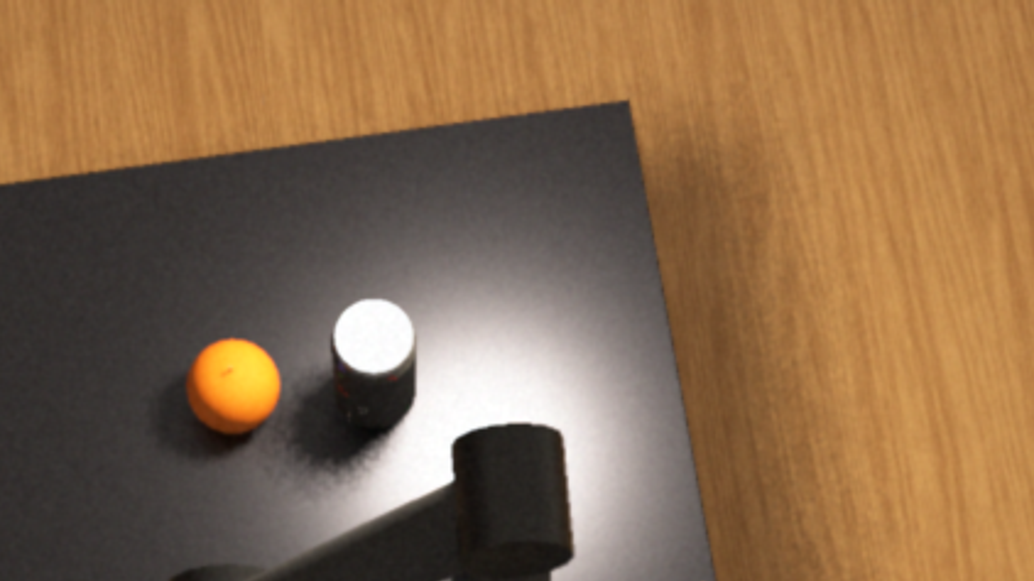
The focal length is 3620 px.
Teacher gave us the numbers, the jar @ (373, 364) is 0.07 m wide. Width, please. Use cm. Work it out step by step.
Actual size = 7.0 cm (from the question)
So the width is 7.0 cm.
